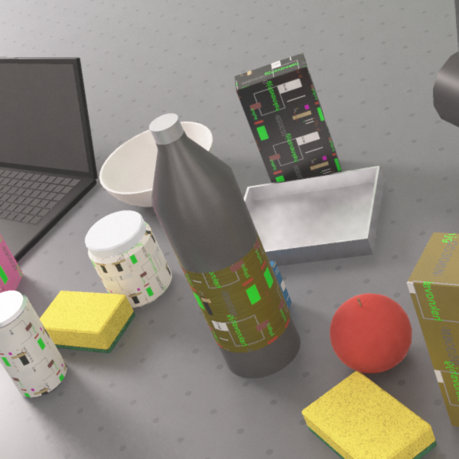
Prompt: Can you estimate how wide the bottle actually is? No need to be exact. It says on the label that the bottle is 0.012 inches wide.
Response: That 0.012 inches doesn't fit this picture. I'd estimate 3 inches.

